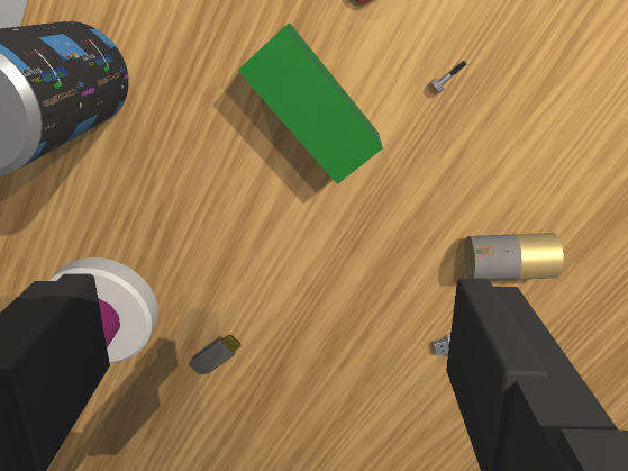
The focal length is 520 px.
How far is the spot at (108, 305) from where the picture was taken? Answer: 40.4 cm.
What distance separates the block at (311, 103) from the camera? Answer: 31.2 cm.
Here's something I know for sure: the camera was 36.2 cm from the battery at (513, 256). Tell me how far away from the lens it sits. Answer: 36.2 cm.
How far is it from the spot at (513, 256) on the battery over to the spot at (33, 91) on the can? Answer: 30.6 cm.
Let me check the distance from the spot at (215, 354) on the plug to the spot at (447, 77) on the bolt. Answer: 28.3 cm.
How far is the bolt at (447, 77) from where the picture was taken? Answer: 33.6 cm.
